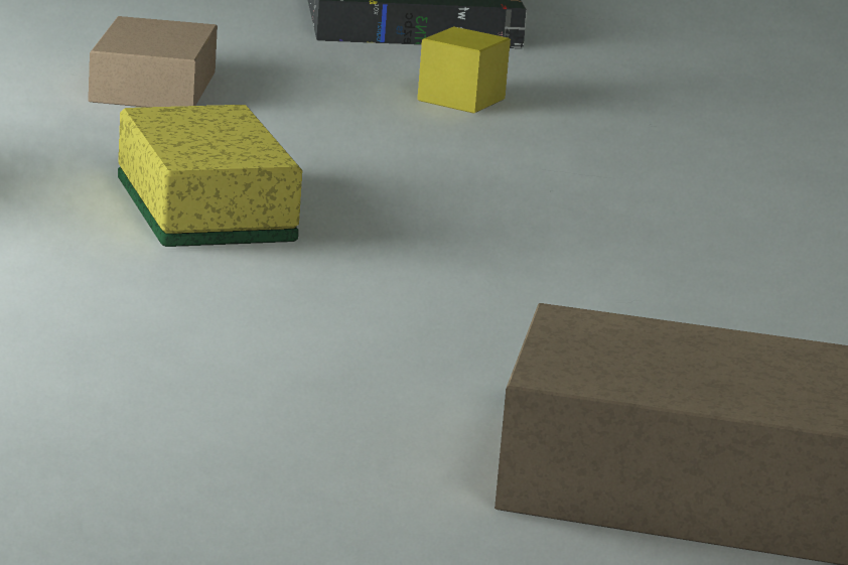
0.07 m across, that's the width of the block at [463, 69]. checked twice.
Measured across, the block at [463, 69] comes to 0.07 m.
